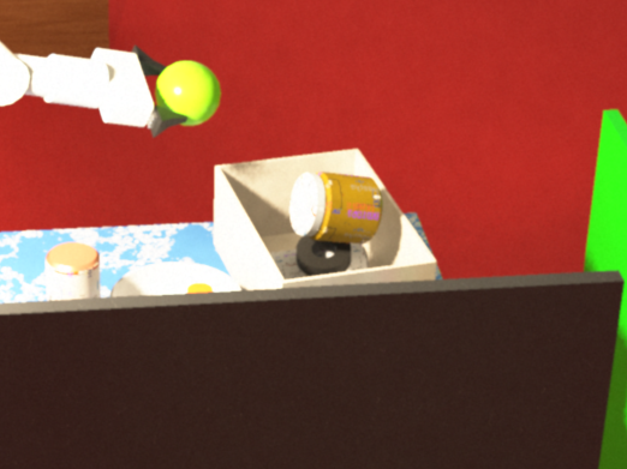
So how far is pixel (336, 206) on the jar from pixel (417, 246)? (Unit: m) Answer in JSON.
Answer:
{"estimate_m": 0.11}
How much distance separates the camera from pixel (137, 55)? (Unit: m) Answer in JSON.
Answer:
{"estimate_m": 2.62}
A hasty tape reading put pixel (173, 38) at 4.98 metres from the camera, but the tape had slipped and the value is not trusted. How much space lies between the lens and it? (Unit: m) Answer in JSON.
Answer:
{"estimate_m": 5.29}
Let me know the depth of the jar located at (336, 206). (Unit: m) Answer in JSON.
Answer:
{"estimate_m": 2.56}
